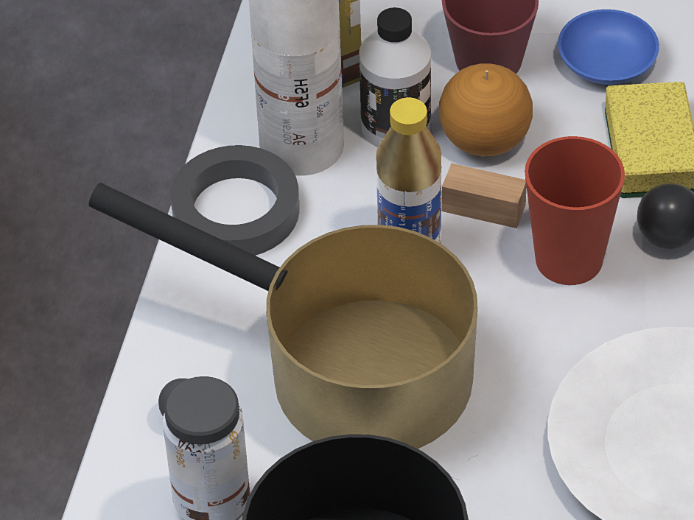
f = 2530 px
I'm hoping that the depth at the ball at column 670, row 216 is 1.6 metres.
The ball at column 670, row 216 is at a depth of 2.2 metres.
